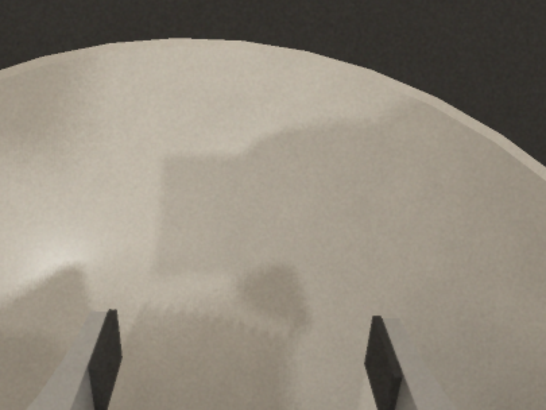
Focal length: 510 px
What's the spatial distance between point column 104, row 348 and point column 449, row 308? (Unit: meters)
approx. 0.08 m

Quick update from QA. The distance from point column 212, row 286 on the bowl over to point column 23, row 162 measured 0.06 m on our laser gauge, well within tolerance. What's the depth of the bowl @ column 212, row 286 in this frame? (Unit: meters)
approx. 0.14 m

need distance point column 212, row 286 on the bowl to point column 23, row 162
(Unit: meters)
0.06 m

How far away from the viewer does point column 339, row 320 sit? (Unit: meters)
approx. 0.14 m

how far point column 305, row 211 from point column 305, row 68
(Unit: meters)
approx. 0.04 m

